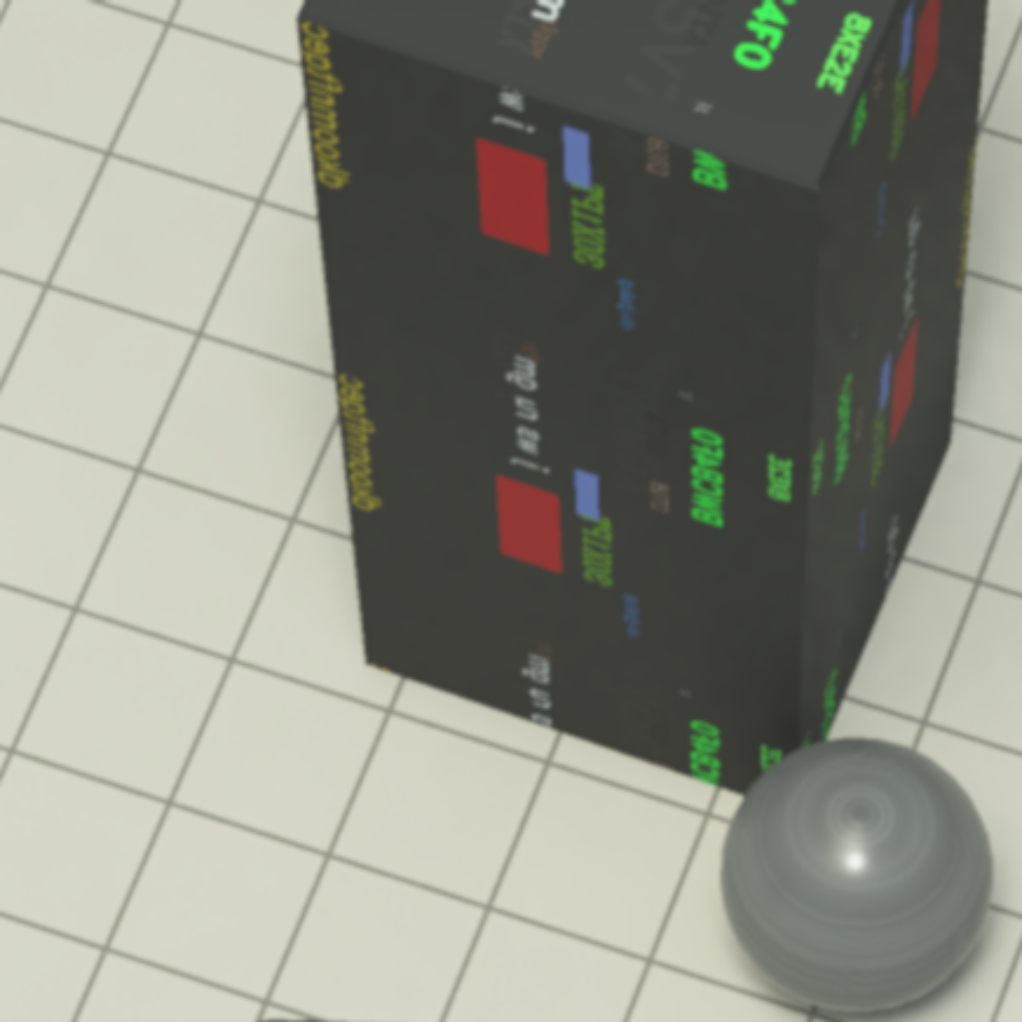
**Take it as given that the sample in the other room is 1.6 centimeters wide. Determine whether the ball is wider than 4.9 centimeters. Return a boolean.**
false

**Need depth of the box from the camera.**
Roughly 77.8 centimeters.

